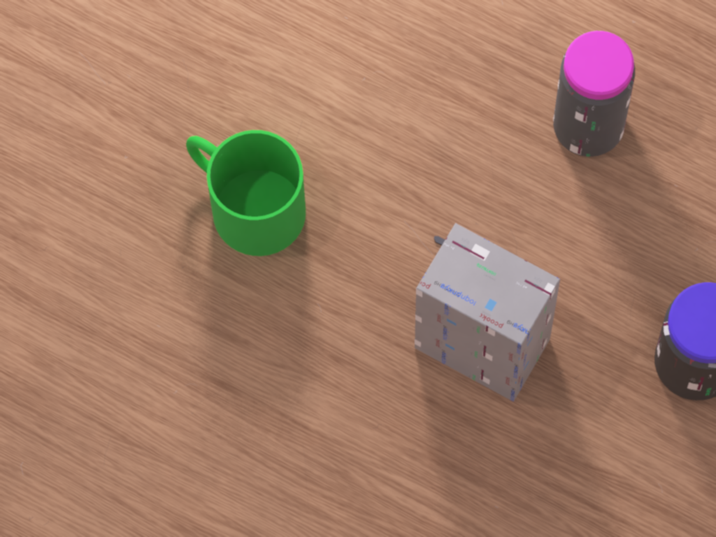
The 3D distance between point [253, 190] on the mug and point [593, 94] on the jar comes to 0.33 m.
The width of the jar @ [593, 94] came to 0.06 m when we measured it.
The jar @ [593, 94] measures 0.06 m across.
